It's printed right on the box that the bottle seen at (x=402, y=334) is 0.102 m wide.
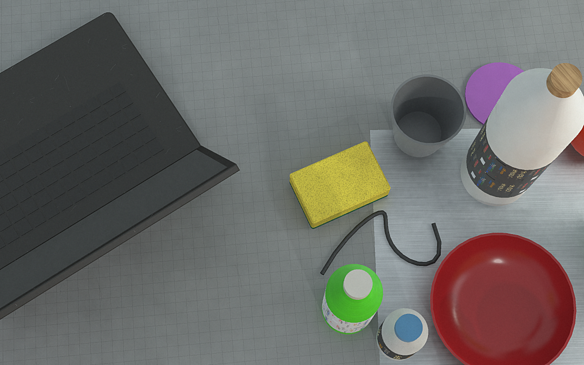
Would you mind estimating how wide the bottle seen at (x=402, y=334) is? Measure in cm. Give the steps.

Physical span ≈ 10.2 cm (as stated)
No estimate is needed, so the answer is 10.2 cm.
